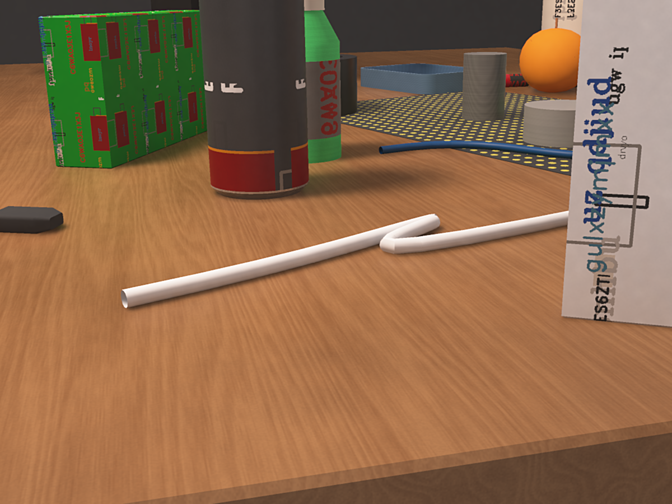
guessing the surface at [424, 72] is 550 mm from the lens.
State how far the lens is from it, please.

The depth at the surface at [424, 72] is 982 mm.

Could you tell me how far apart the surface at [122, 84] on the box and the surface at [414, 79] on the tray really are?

A straight line from the surface at [122, 84] on the box to the surface at [414, 79] on the tray would be 415 mm long.

